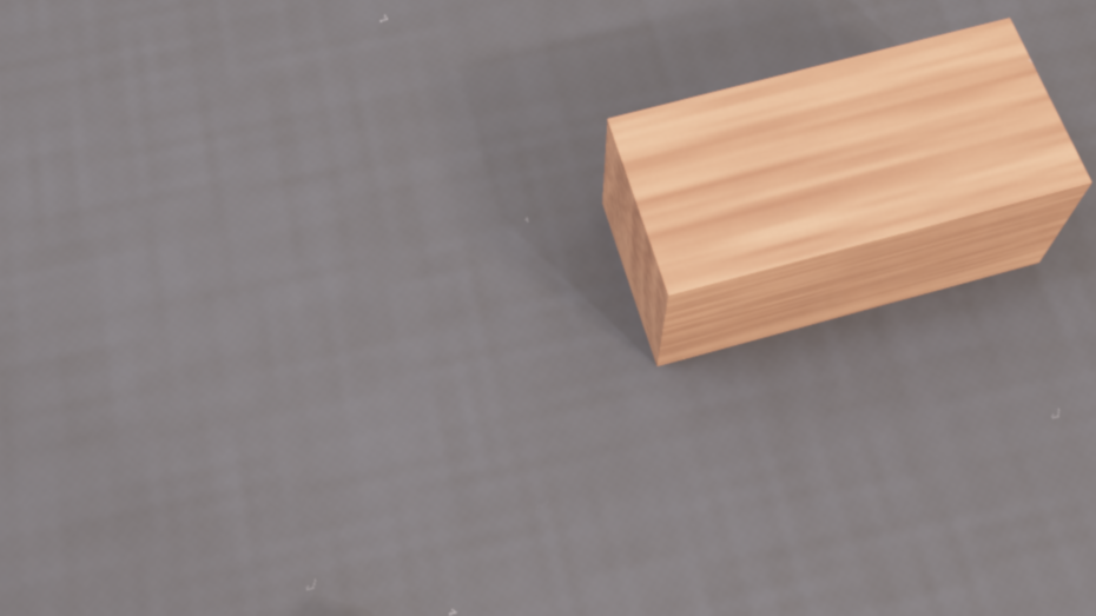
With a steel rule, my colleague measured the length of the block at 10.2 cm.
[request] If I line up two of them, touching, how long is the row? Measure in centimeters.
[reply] 20.4 cm
